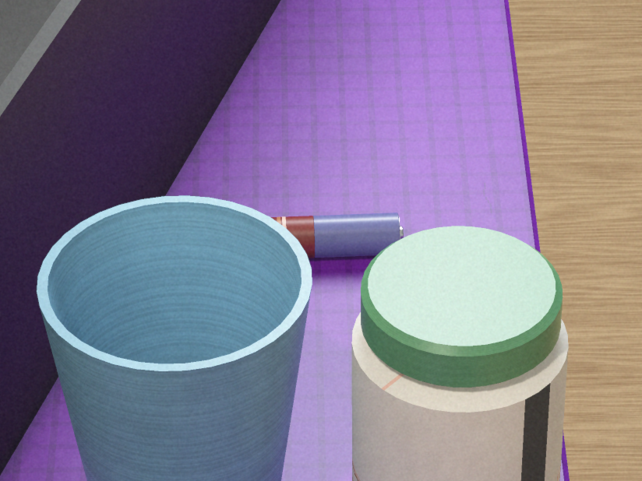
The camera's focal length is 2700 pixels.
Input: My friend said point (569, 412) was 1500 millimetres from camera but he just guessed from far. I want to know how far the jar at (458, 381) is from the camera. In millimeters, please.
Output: 729 millimetres
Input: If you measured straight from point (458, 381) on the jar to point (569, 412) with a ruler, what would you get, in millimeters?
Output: 1387 millimetres
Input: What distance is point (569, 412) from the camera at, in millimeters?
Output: 2104 millimetres
